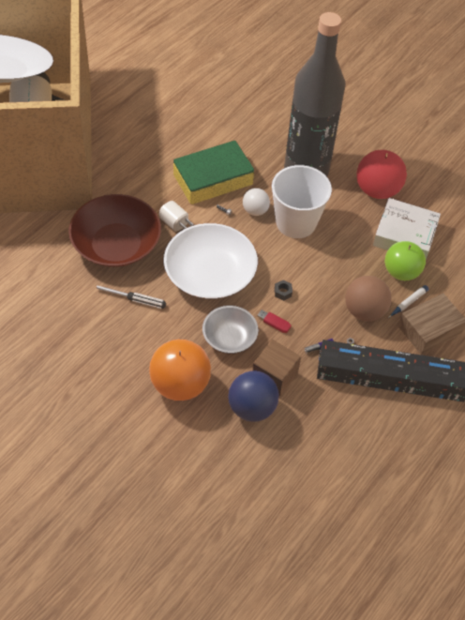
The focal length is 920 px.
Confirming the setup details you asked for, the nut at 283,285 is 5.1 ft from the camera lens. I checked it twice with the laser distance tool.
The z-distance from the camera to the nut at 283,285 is 5.1 ft.
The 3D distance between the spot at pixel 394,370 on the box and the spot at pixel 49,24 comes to 2.9 ft.
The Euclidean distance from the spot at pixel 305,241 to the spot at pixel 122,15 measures 2.3 ft.
